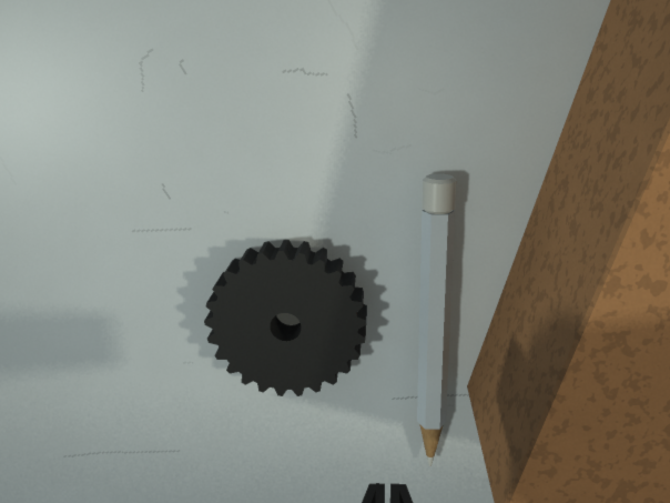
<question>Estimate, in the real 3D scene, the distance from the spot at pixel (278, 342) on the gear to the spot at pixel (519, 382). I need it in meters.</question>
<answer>0.075 m.</answer>
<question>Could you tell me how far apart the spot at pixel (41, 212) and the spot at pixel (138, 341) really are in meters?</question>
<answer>0.05 m.</answer>
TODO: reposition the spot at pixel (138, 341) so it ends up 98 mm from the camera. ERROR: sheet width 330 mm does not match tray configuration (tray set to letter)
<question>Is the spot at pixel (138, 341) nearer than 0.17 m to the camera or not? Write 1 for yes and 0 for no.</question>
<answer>0</answer>
